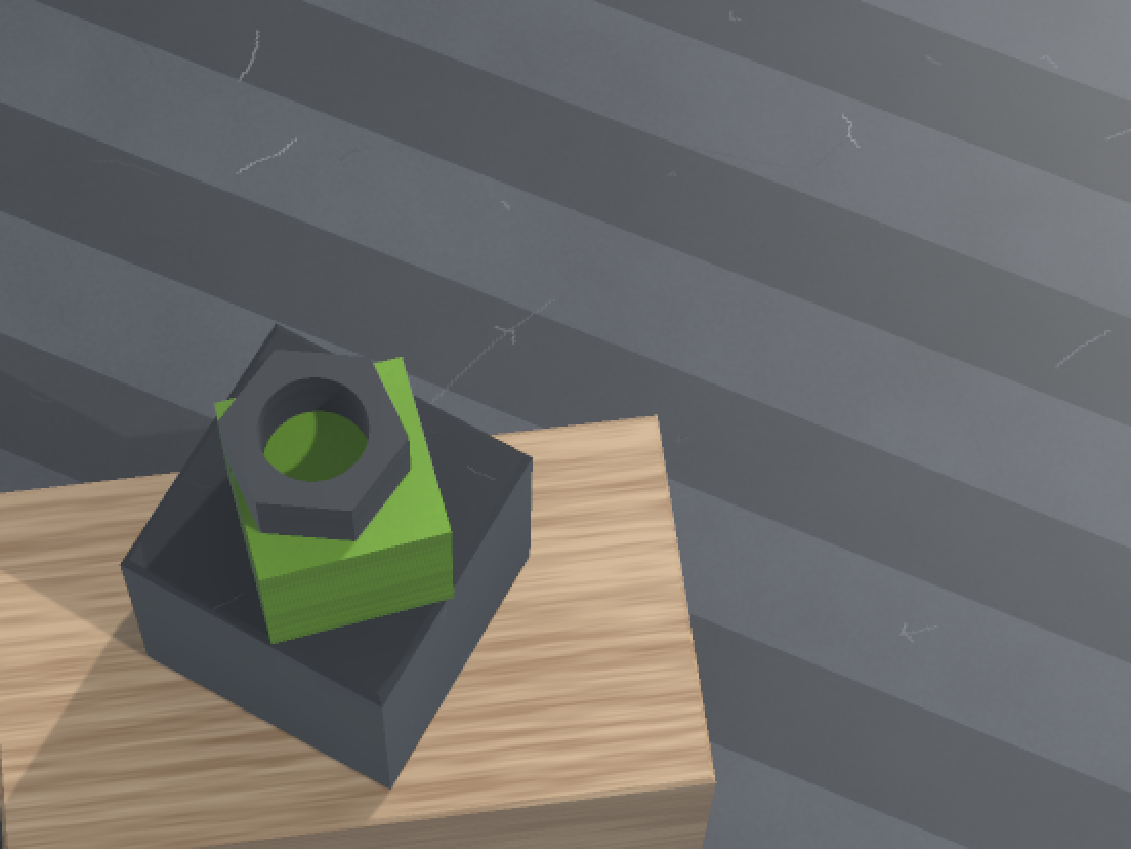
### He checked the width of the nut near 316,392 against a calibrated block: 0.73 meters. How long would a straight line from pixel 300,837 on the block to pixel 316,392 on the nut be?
The distance is about 0.077 meters.

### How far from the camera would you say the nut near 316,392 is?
It's roughly 0.391 meters from the lens.

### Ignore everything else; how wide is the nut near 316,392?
Roughly 0.02 meters. The 0.73 meters figure must have the wrong number or unit.

